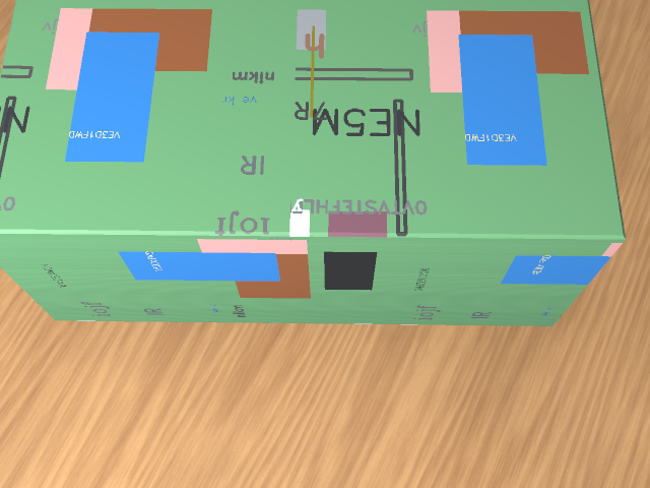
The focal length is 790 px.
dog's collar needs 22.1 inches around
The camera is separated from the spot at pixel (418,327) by 9.8 inches.
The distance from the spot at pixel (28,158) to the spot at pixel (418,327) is 5 inches.
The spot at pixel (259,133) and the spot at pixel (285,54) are 1 inch apart.
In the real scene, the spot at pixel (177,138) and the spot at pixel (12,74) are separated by 1.9 inches, point to point.
